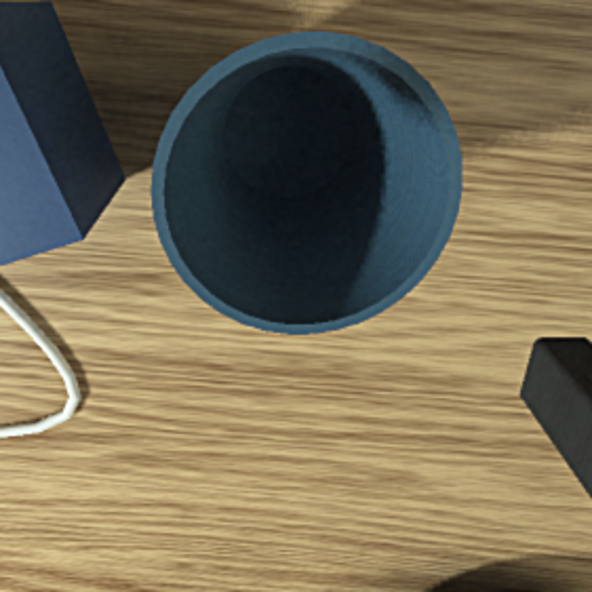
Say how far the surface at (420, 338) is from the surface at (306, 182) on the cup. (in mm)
approximately 84 mm
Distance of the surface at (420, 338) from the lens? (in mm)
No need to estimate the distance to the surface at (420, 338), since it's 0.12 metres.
120 mm
